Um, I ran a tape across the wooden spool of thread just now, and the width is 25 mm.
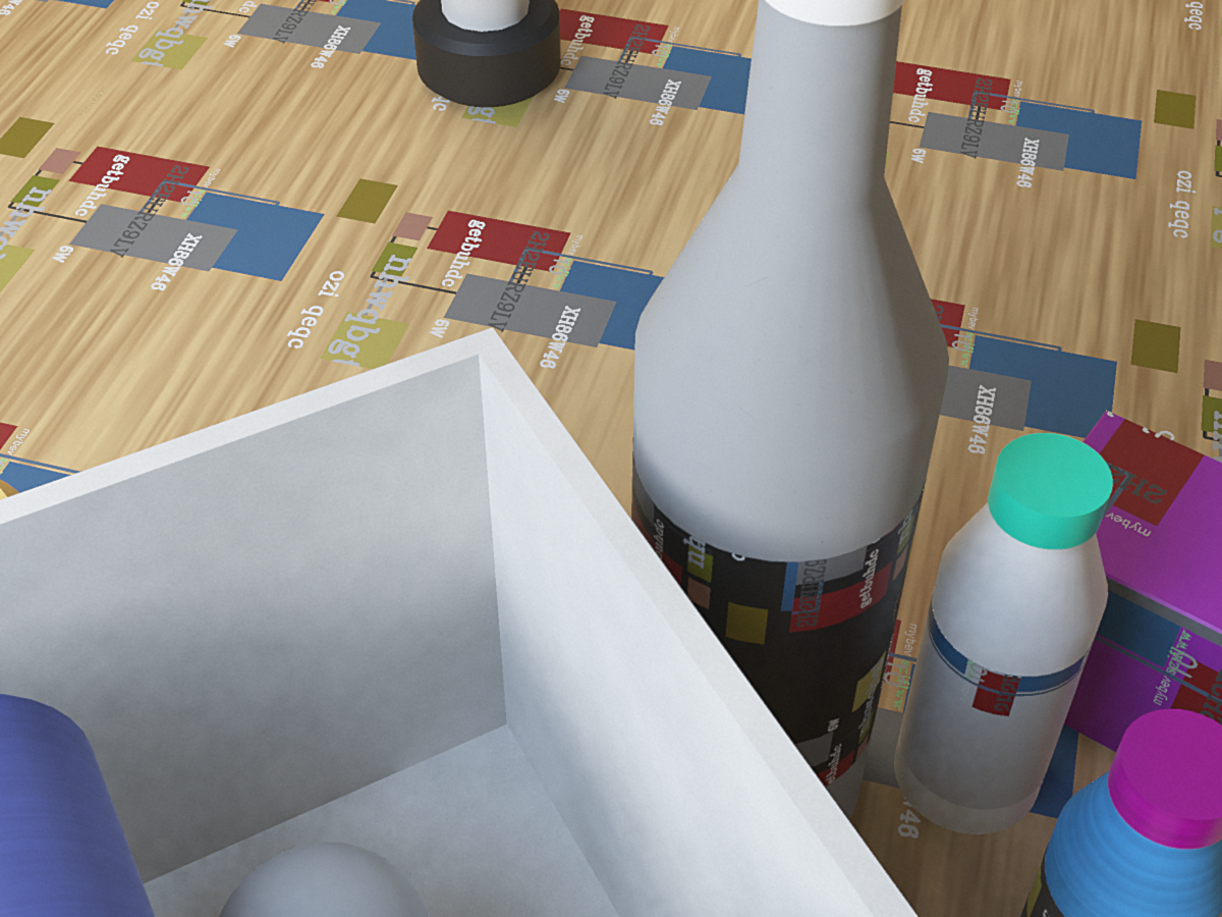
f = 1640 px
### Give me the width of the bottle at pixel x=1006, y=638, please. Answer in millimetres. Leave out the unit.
45

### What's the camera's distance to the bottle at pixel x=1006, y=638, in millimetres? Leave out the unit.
445

